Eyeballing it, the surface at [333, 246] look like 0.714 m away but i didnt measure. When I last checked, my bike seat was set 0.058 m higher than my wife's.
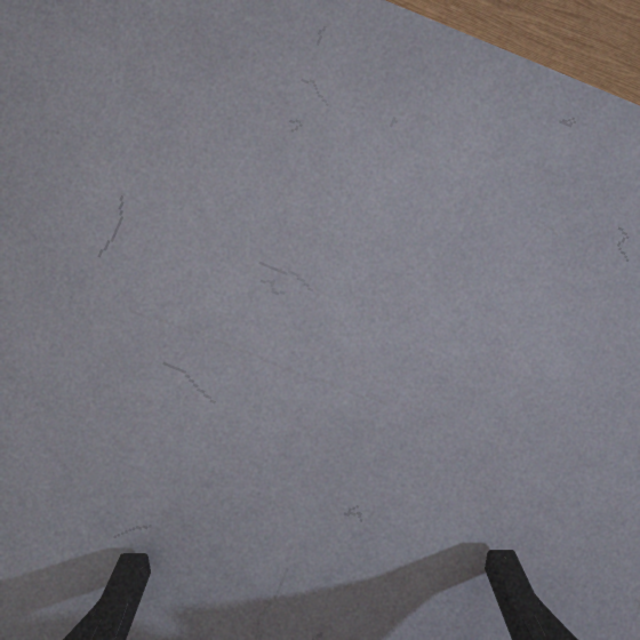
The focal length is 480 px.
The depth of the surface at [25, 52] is 0.135 m.
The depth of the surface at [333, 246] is 0.134 m.
